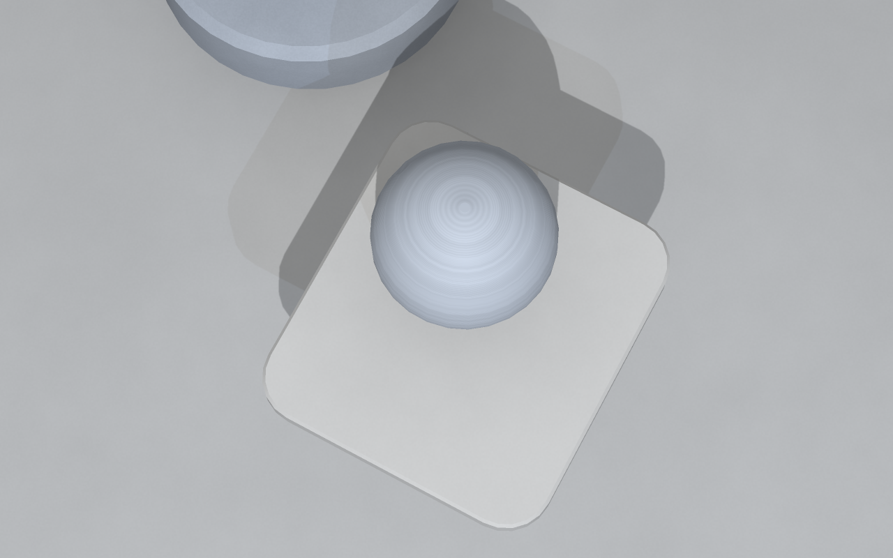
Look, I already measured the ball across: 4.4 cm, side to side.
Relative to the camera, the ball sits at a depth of 51 cm.
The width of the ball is 4.4 cm.
